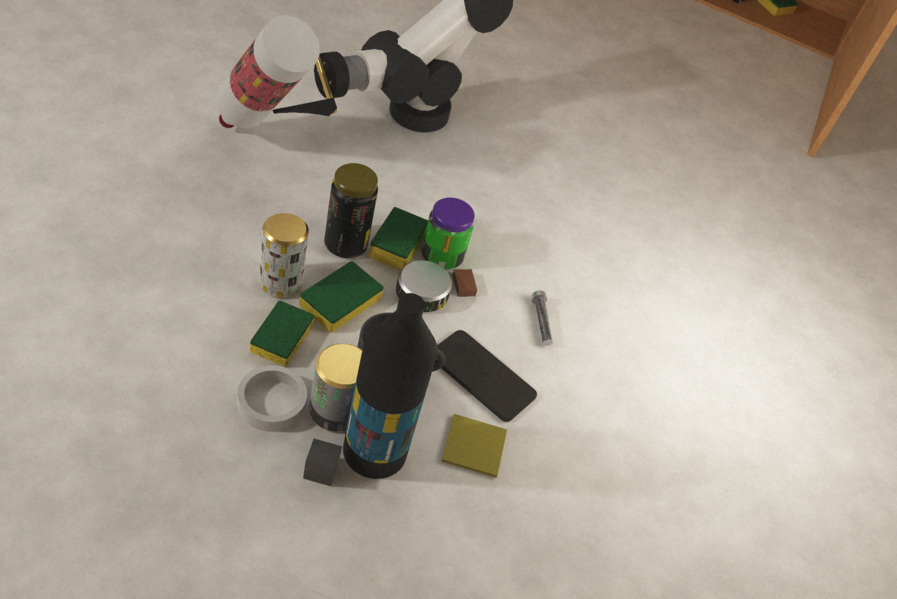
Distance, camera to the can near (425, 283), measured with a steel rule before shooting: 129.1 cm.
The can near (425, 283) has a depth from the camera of 129.1 cm.
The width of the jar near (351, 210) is 5.9 cm.
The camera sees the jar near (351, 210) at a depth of 126.1 cm.
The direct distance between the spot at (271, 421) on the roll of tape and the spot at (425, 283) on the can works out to 29.9 cm.
